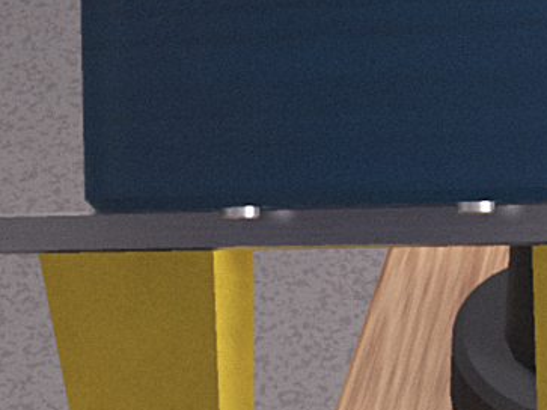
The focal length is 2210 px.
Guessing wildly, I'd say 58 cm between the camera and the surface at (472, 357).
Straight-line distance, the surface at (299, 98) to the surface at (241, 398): 4.9 cm.
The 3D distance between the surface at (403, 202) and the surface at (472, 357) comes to 48.8 cm.
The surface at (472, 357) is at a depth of 77.7 cm.
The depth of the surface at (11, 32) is 203.7 cm.
